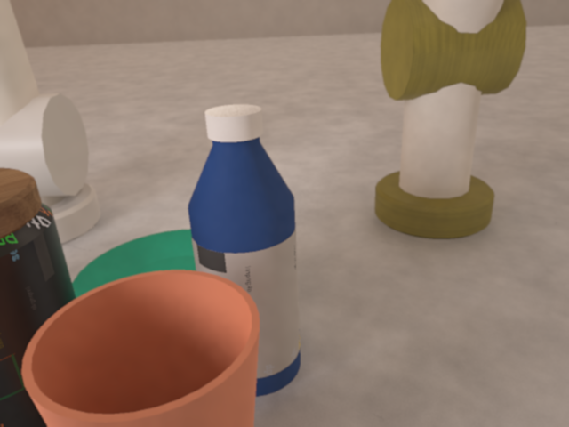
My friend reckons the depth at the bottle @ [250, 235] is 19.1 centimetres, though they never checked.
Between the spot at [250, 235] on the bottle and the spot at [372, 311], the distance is 16.1 centimetres.
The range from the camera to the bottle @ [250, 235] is 24.5 centimetres.
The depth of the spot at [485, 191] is 48.3 centimetres.
